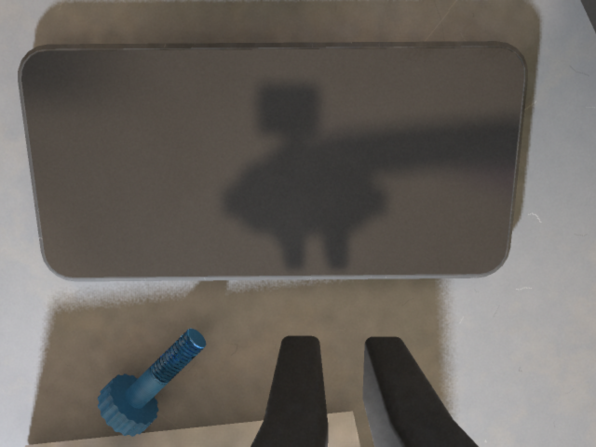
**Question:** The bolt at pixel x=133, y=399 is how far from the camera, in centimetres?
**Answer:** 14.6

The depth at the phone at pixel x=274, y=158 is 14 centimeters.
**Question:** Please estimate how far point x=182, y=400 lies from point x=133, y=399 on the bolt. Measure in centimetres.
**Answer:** 2.1

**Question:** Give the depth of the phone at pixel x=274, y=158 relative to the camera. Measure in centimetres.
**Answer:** 14

